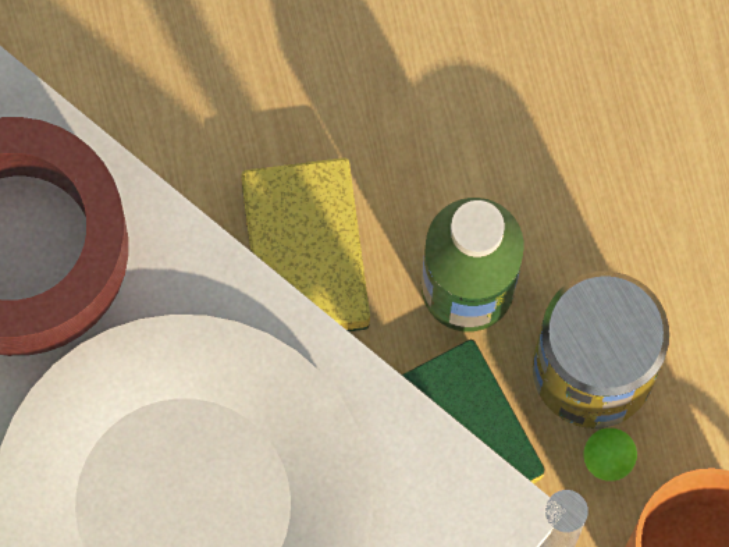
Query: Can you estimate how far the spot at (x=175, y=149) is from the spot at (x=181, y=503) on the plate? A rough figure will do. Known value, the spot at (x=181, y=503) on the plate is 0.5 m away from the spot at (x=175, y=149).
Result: 0.5 m
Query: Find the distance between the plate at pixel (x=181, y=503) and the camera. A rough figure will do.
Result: ~2.1 m
